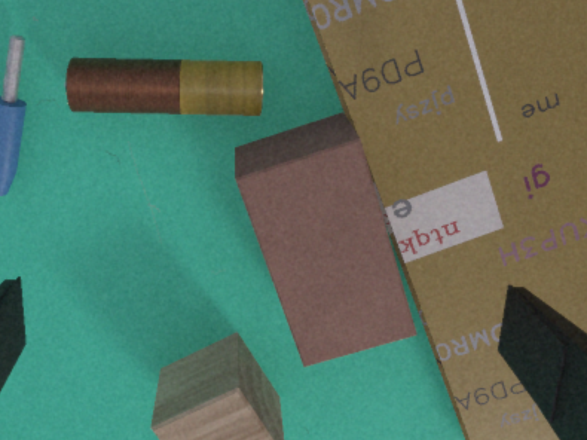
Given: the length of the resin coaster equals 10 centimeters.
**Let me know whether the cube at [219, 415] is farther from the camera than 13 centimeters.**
Yep

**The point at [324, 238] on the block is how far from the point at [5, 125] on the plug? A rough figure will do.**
The straight-line distance between the point at [5, 125] on the plug and the point at [324, 238] on the block is 9 centimeters.

